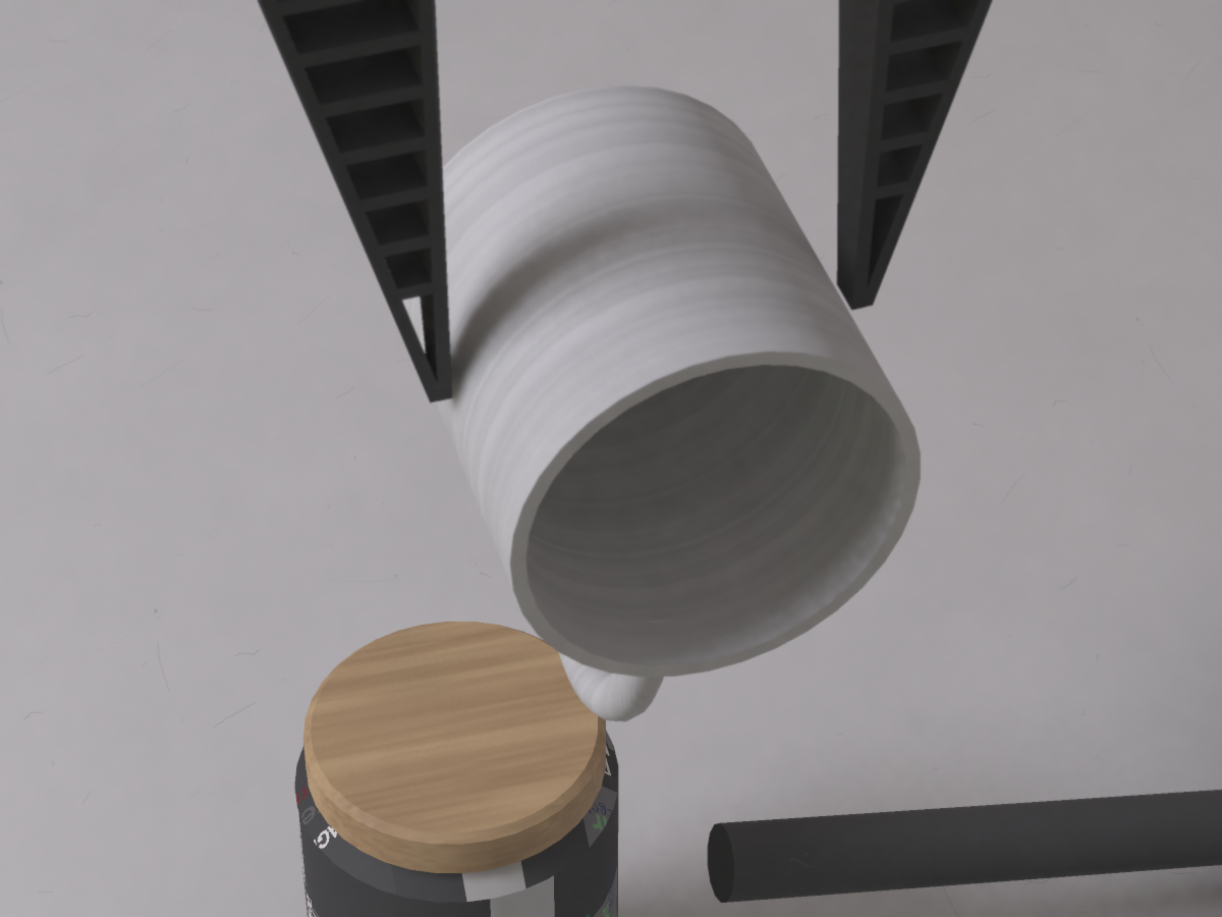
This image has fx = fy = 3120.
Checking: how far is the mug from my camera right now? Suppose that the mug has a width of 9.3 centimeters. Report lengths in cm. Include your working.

Real size ≈ 9.3 cm (from the question)
Edges: (468, 479), (829, 278)
Size in pixels = √((829 − 468)² + (479 − 278)²) = 413 px
Distance from the camera = focal length × real size / size in pixels = 3120 × 9.3 / 413 = 70.3 cm
